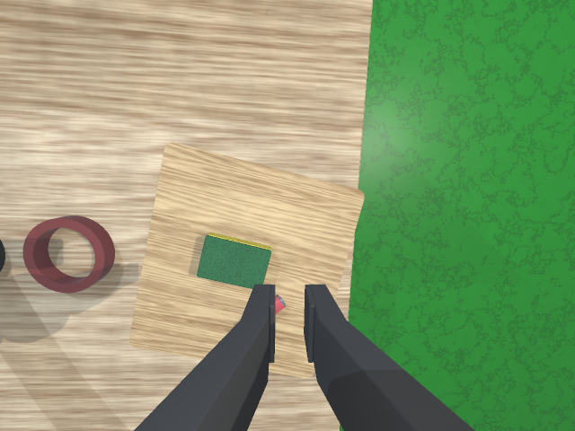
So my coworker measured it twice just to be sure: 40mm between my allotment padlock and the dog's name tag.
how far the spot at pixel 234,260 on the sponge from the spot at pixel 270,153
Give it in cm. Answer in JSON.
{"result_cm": 15.4}
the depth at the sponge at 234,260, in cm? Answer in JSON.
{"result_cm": 36}
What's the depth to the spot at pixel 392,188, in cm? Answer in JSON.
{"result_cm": 105.3}
